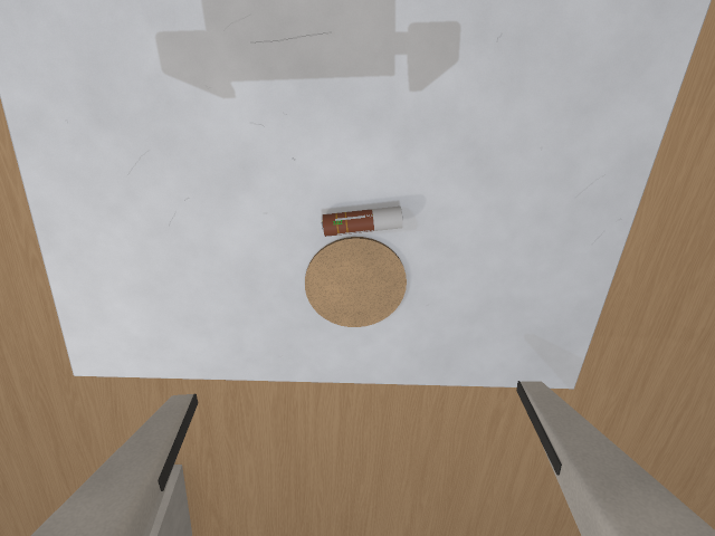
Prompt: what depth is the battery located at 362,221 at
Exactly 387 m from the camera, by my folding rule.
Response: I think there's been a mix-up: it looks like 387 millimeters, not 387 m.

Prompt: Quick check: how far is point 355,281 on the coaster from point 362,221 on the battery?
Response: That's roughly 65 millimeters.

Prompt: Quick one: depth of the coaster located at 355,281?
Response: 428 millimeters.

